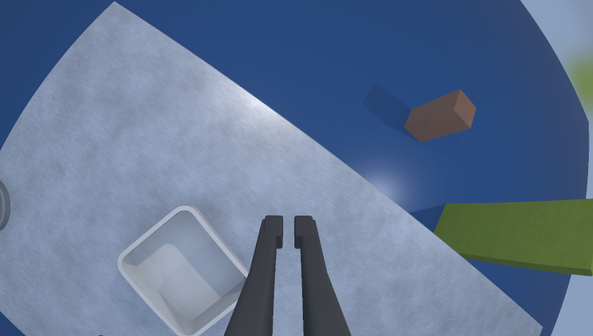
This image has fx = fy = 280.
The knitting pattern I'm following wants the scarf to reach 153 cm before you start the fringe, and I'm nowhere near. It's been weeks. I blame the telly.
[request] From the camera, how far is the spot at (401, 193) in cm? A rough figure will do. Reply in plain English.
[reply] Looks like 159 cm.
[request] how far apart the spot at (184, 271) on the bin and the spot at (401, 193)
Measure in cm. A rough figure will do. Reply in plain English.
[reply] Estimated: 145 cm.
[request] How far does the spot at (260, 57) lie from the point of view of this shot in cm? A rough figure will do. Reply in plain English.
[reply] The depth is 141 cm.
